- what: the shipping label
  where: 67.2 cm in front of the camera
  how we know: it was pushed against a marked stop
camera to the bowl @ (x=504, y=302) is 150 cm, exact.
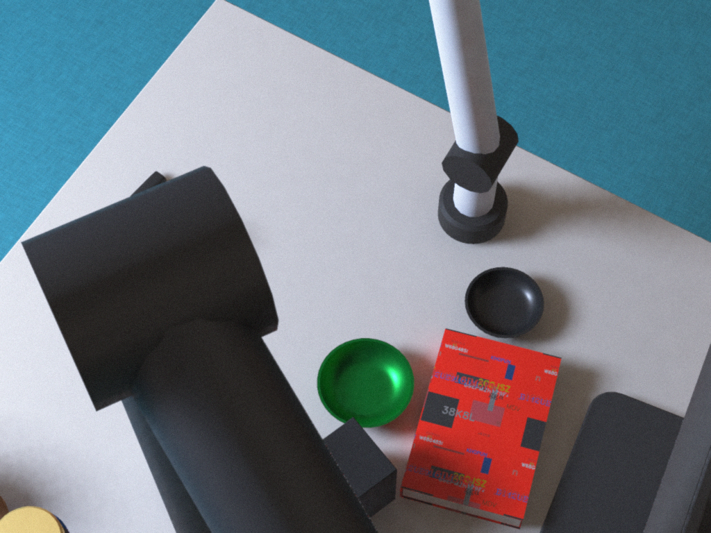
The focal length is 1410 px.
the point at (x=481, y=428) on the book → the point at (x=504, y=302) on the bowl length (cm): 15.7
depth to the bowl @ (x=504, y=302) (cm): 150
